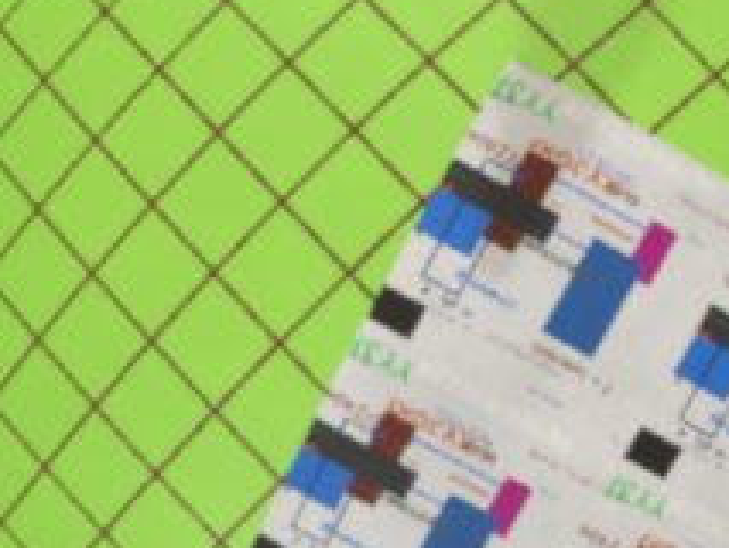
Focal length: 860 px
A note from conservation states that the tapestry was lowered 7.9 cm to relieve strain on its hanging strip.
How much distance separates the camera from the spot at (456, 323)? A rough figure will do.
27 cm
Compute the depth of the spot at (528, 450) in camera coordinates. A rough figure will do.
27 cm
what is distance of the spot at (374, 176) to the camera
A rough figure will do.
28 cm
